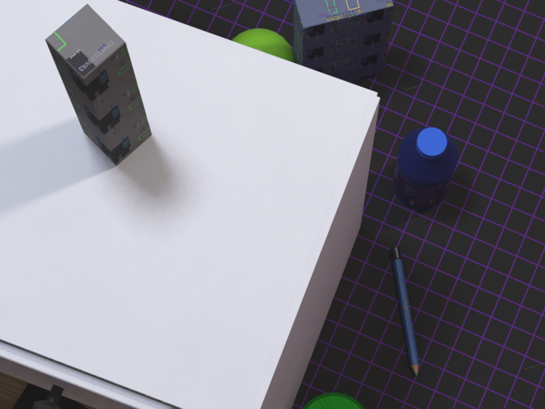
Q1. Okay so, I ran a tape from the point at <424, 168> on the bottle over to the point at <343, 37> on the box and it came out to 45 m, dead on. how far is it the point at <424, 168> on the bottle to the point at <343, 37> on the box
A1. It looks closer to 0.16 m, so I'd double-check that 45 m.

